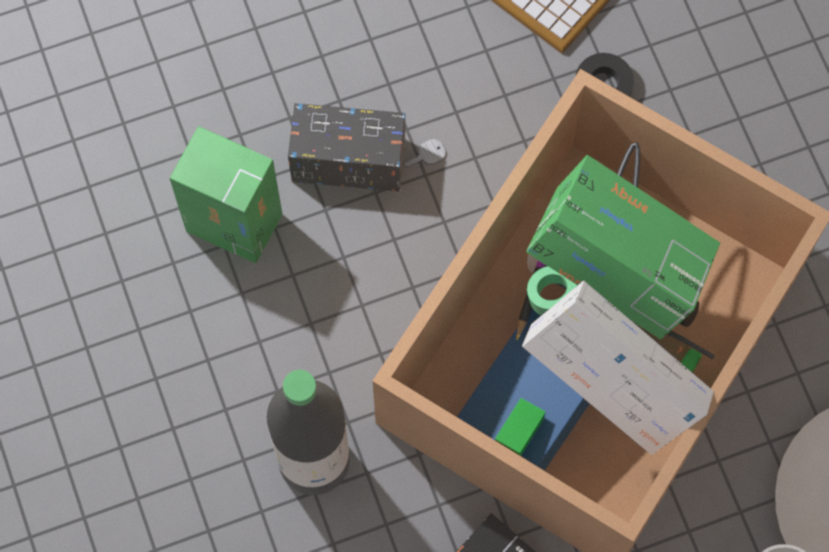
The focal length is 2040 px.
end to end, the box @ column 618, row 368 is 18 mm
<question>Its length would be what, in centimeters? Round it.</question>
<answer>That 18 mm doesn't fit this picture. I'd estimate 18 centimetres.</answer>
